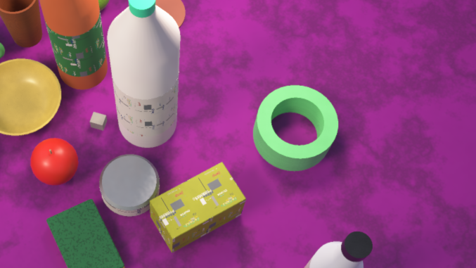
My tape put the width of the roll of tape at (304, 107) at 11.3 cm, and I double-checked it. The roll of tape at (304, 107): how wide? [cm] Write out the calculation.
Physical size = 11.3 cm (your figure)
There's nothing to calculate: the width is 11.3 cm.
